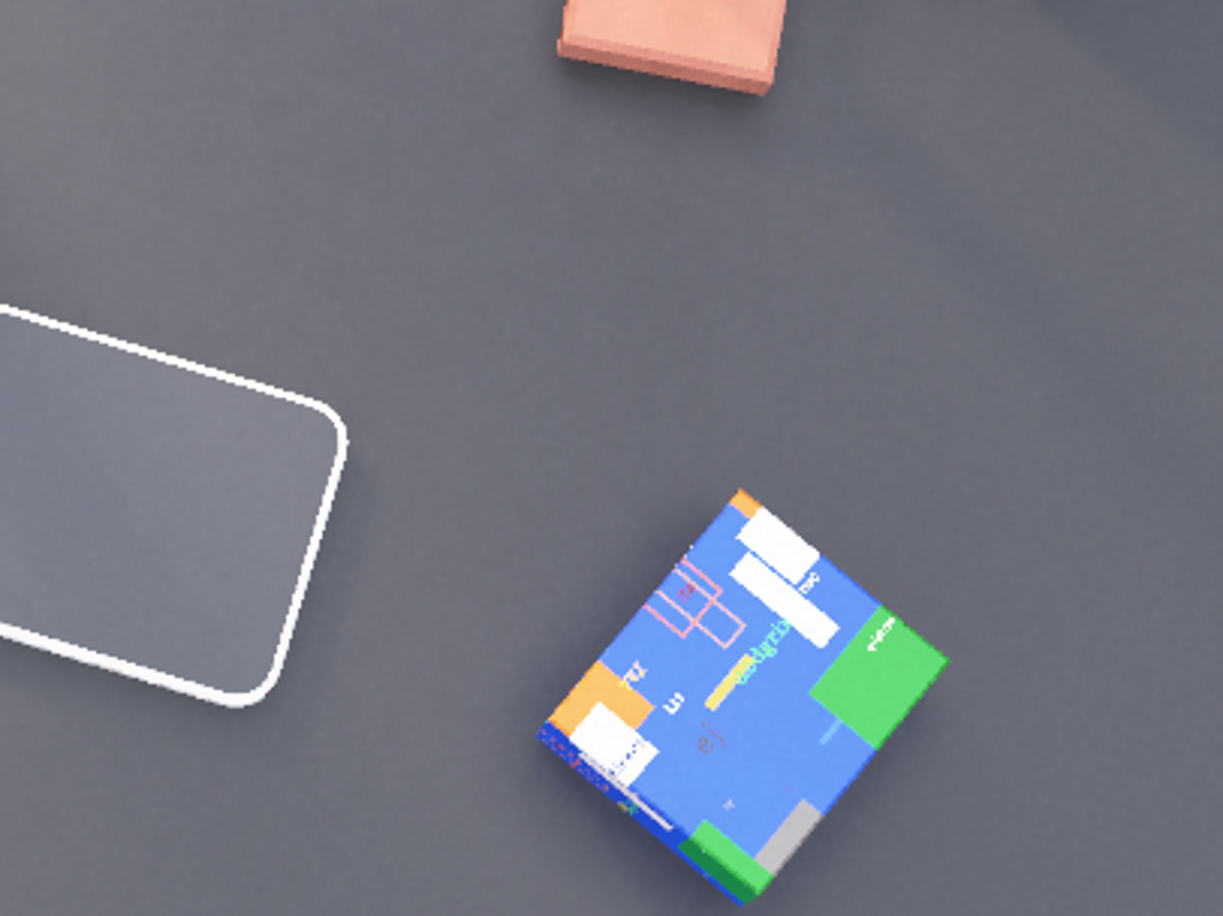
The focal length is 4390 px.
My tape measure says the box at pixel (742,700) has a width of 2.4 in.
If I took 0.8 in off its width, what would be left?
1.6 in
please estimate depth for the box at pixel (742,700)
39.9 in
